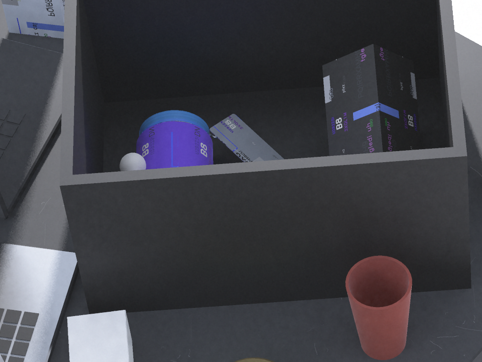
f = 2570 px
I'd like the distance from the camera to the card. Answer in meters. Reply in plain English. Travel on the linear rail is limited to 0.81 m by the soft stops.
It's 2.78 m away.

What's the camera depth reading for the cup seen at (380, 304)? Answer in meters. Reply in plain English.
2.63 m, roughly.

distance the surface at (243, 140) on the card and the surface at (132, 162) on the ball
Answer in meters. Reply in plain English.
I'd say 0.15 m.

